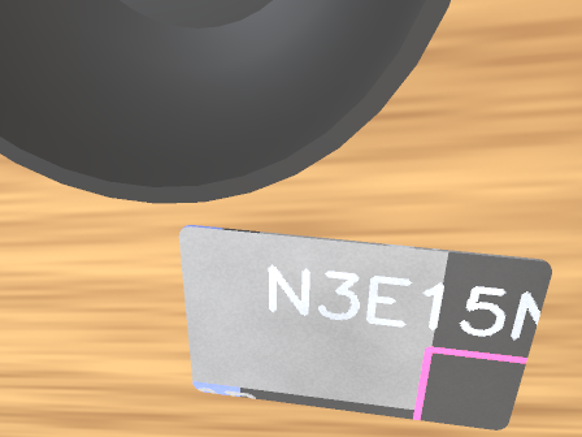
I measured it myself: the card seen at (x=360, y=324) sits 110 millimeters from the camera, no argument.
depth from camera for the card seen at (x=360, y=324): 110 millimeters
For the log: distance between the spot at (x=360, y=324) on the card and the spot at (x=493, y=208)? About 34 millimeters
